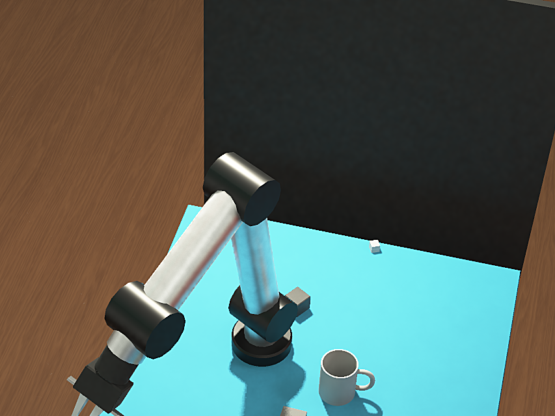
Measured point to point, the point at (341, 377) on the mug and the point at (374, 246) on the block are 0.4 m apart.
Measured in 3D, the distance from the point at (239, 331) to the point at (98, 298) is 1.3 m.
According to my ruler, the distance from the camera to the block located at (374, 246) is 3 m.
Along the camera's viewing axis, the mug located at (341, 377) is 2.6 m out.
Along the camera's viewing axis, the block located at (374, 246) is 3 m out.
